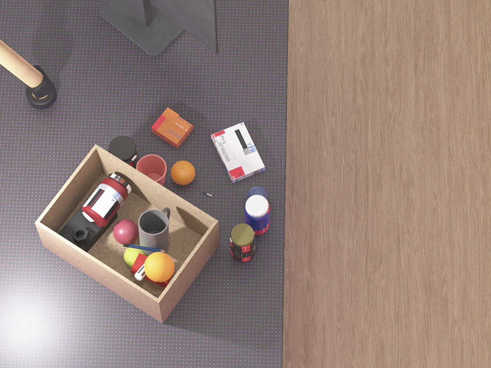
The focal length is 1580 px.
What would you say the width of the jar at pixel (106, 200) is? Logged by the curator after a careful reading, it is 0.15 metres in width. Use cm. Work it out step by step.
Real span: about 15.0 cm (given)
So the width is 15.0 cm.
